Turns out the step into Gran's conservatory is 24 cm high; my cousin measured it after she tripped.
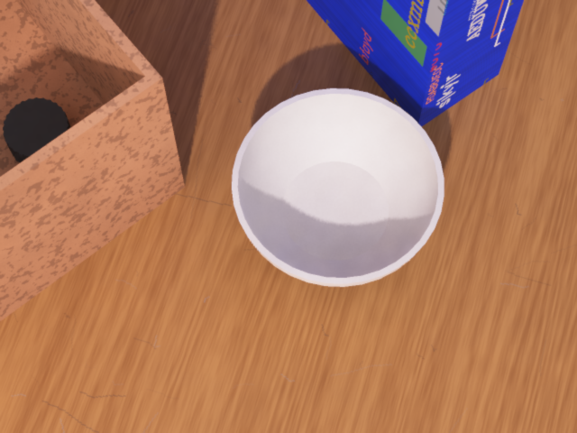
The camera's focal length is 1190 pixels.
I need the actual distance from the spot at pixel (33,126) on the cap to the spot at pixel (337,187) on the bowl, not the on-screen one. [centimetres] 16.1 centimeters.
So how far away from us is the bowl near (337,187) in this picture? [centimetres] 62.1 centimeters.
